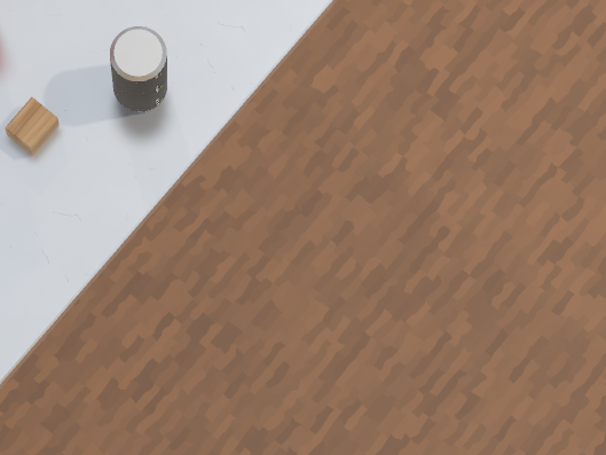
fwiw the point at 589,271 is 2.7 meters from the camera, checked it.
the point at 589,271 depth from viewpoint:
2.7 meters
